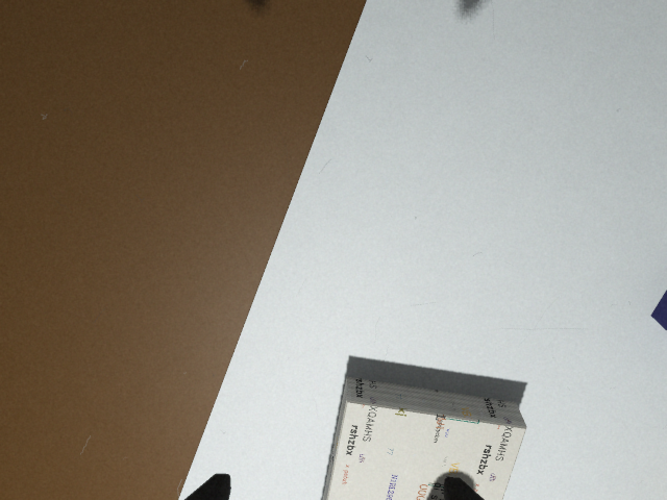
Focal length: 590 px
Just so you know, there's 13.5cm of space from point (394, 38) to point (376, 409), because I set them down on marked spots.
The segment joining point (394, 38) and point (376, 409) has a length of 13.5cm.
